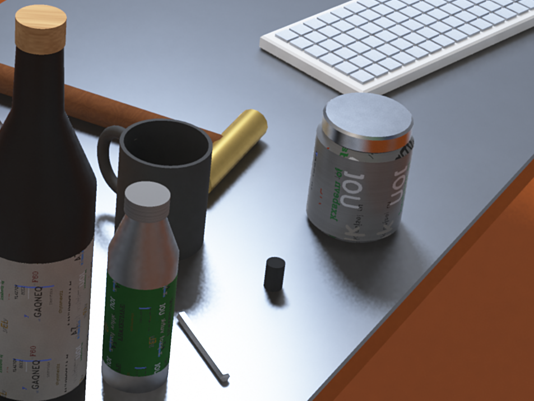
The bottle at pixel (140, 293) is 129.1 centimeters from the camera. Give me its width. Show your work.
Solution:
Distance = 129.1 cm (given)
Edge pixels: (106, 284), (175, 289)
Apparent size = √((175 − 106)² + (289 − 284)²) = 69 px
Focal length ≈ 1730 px
Actual size = distance × apparent size / focal length = 129.1 × 69 / 1730 = 5.1 cm
